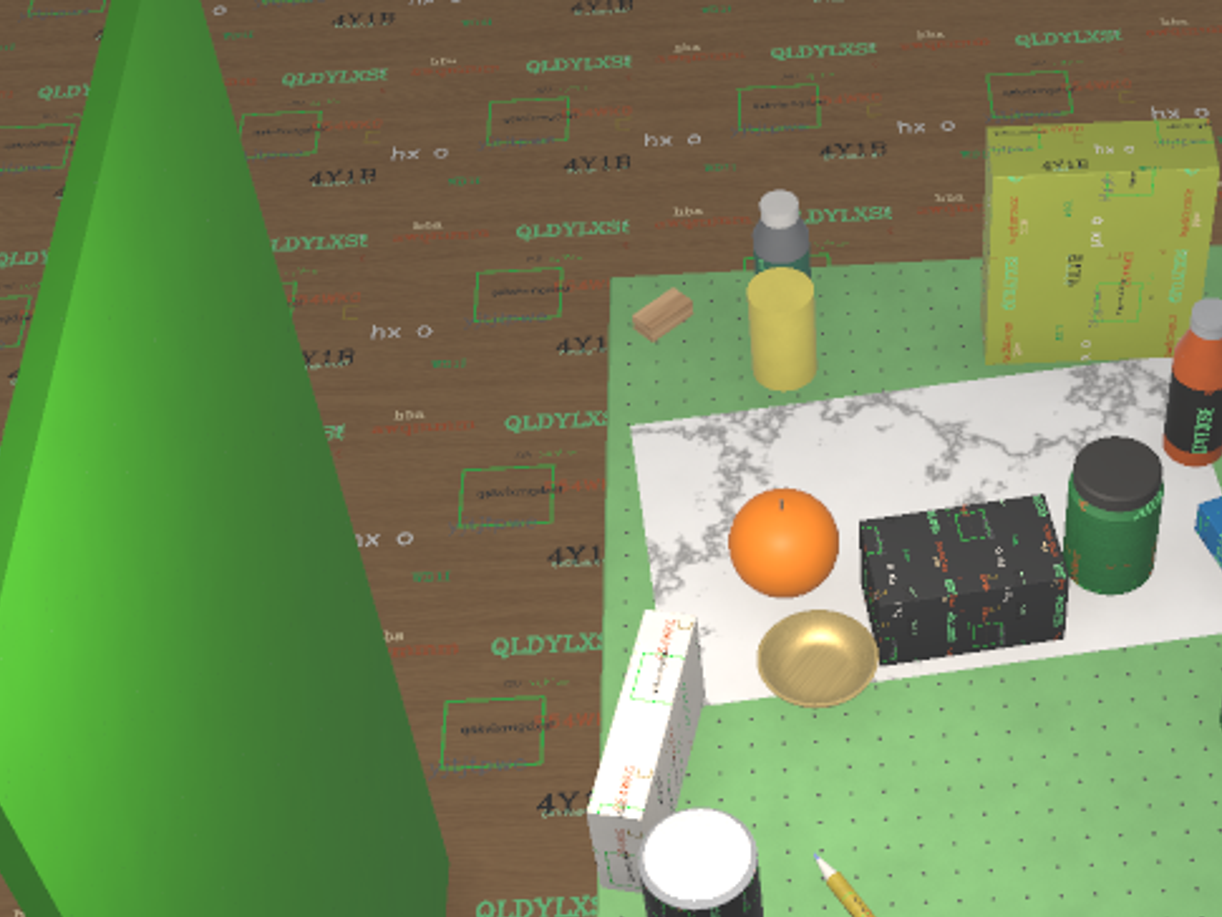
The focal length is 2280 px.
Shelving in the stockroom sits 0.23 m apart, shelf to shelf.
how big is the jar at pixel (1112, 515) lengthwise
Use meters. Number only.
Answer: 0.12
